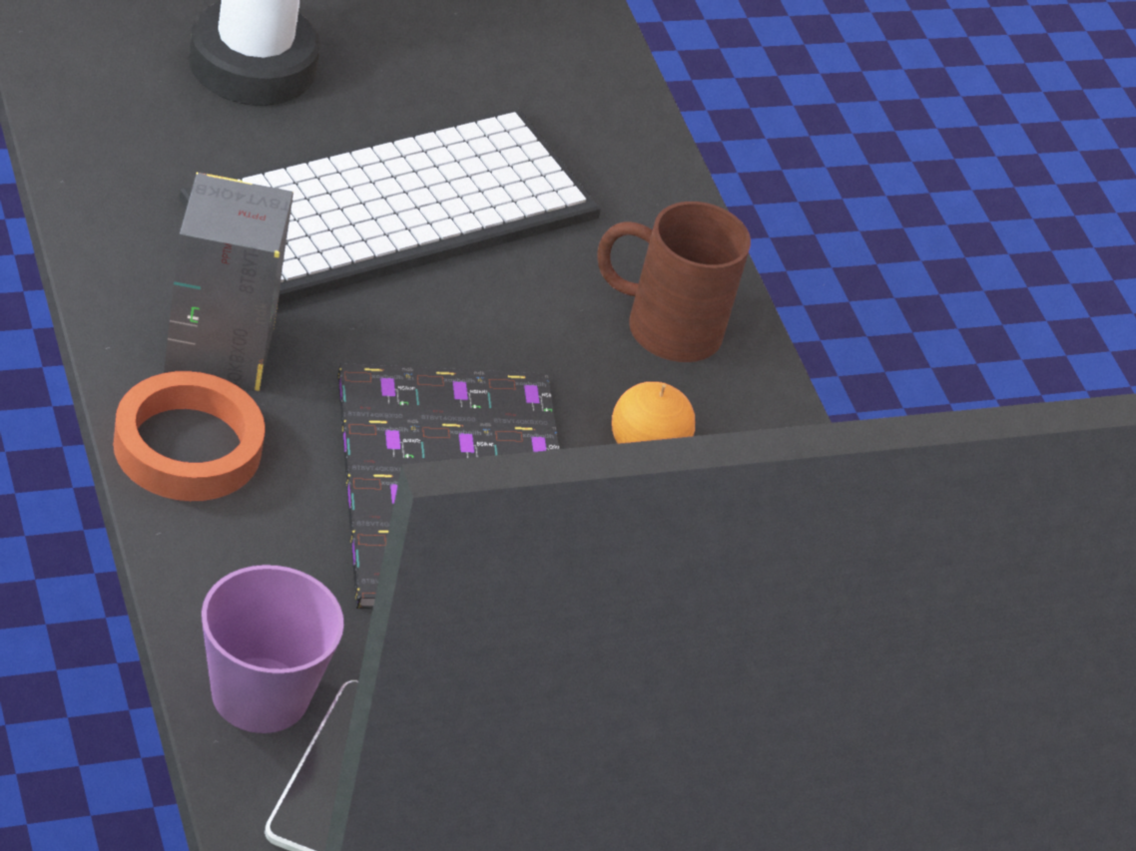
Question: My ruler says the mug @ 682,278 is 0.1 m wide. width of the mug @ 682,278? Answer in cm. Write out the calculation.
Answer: Actual span ≈ 10.0 cm, as given
No estimate is needed, so the answer is 10.0 cm.
